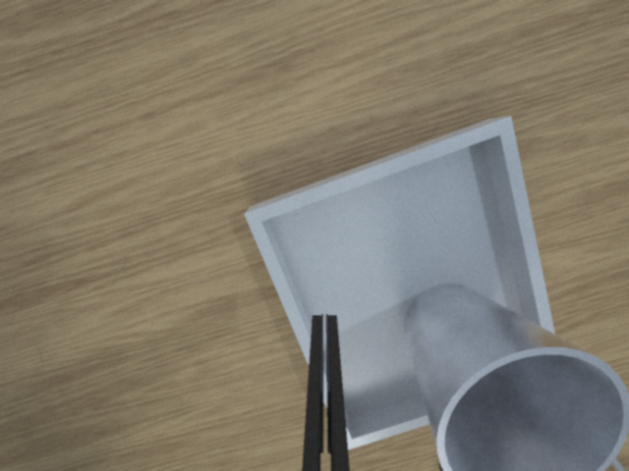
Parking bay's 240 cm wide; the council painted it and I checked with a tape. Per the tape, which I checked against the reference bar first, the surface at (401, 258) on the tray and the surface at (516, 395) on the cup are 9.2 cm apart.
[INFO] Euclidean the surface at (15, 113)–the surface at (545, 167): 29.1 cm.
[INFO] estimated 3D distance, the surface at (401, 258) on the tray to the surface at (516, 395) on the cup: 9.2 cm.
